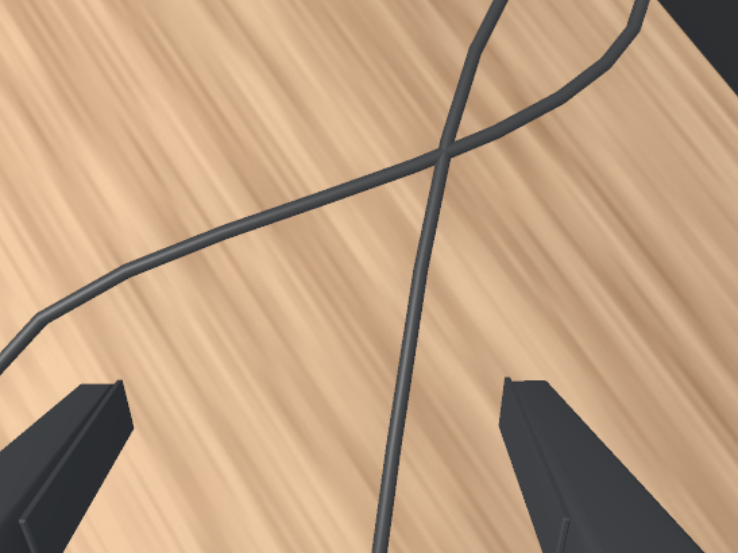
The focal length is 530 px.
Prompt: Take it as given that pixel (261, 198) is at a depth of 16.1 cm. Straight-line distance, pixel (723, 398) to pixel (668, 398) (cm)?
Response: 1.6 cm

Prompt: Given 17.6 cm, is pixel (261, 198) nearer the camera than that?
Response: yep

